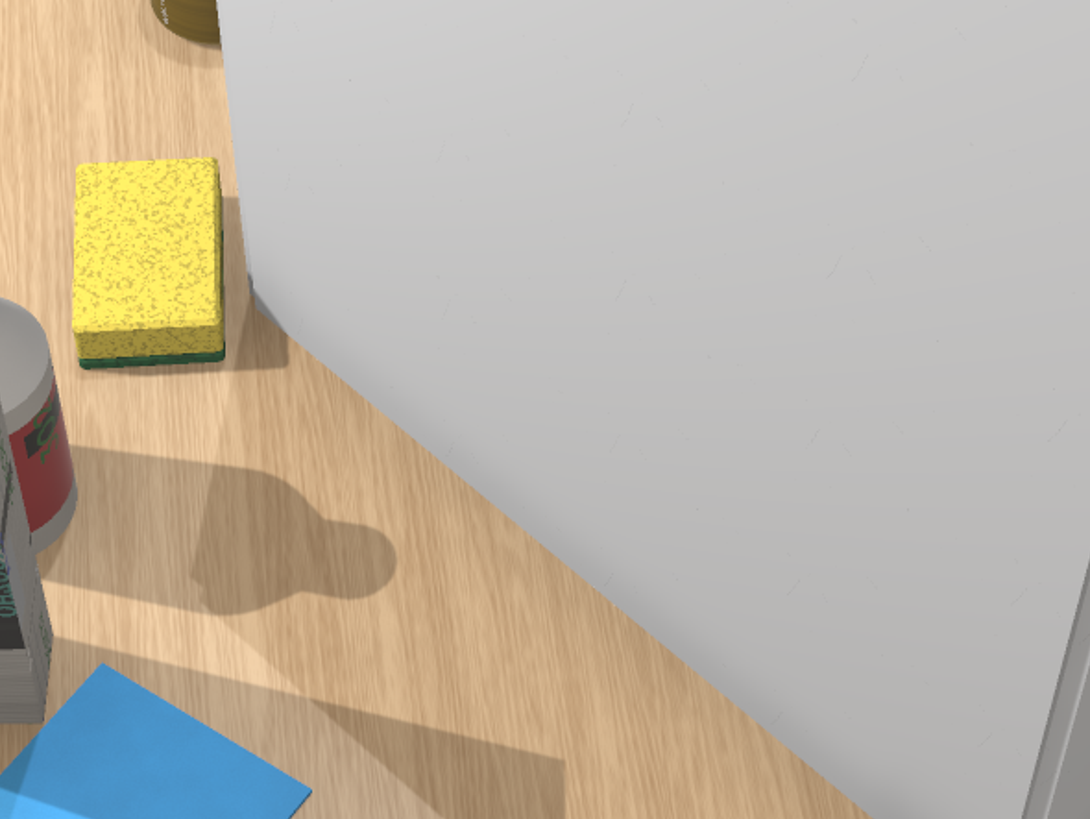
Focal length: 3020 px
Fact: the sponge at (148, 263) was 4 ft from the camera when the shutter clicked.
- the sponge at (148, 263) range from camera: 4 ft
